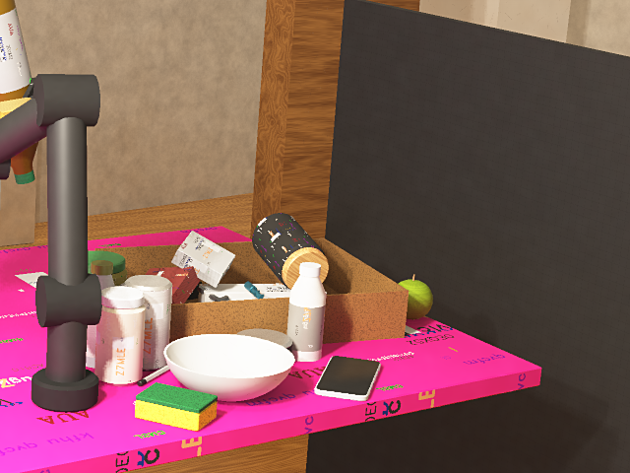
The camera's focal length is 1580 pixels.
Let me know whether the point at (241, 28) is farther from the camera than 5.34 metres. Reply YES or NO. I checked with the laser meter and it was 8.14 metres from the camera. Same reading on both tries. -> YES.
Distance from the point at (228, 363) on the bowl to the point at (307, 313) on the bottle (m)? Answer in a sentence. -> I get 0.19 metres.
